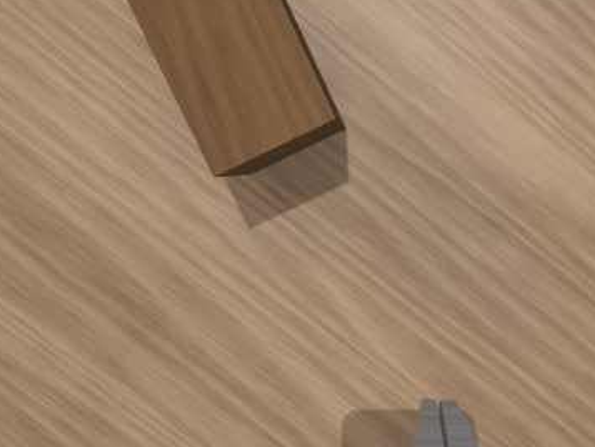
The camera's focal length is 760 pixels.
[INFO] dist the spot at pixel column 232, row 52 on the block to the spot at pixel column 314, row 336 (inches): 4.5
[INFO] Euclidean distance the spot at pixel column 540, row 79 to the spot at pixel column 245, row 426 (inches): 6.7
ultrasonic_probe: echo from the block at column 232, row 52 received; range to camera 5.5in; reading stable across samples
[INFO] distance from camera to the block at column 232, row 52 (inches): 5.5
